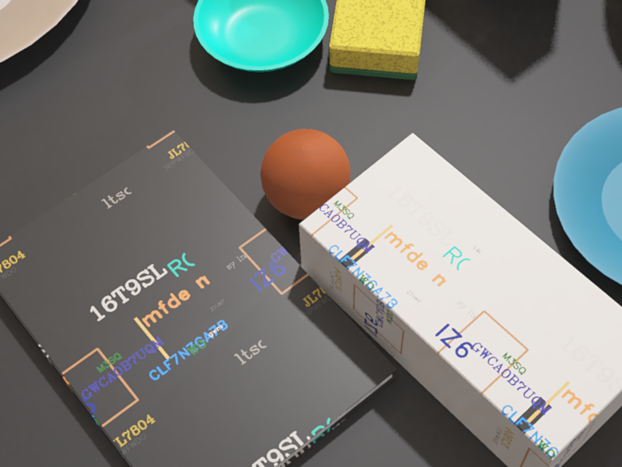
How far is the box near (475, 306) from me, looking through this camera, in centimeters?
60.3 centimetres

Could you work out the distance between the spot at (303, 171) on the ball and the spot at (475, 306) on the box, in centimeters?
13.4 centimetres

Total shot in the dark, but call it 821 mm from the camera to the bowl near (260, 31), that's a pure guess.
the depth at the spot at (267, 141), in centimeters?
73.3 centimetres

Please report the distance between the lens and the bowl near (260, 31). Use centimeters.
77.6 centimetres

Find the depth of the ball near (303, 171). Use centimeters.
65.7 centimetres

